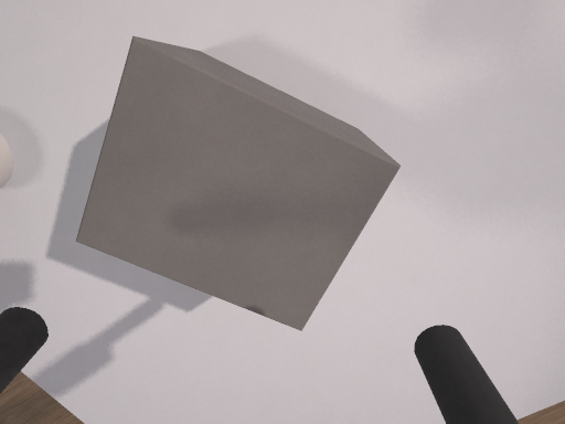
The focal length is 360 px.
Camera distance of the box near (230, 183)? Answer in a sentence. It's about 0.13 m away.
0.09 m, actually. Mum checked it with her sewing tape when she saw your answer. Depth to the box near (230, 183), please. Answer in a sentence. It's 0.09 m away.
